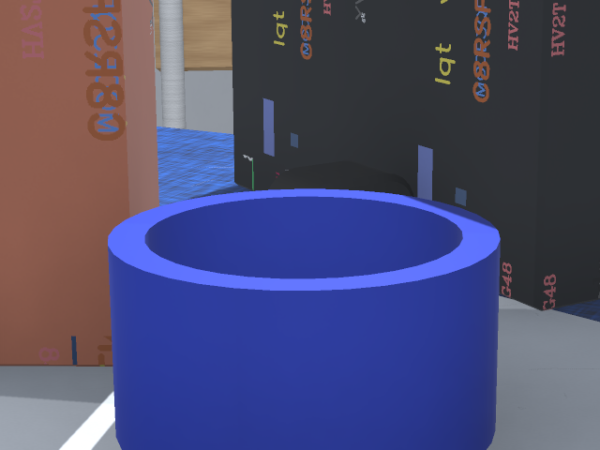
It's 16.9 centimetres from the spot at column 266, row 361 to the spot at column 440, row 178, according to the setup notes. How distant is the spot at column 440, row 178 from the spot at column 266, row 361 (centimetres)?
Straight line: 16.9 centimetres.

